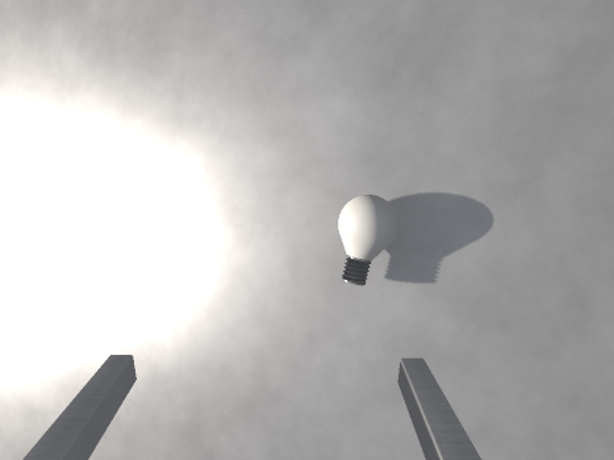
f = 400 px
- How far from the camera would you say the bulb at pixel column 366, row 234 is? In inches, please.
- About 9.6 inches.
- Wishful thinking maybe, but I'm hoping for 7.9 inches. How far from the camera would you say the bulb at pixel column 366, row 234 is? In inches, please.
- That's 9.6 inches.
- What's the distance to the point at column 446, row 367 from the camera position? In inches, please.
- Close to 10.4 inches.
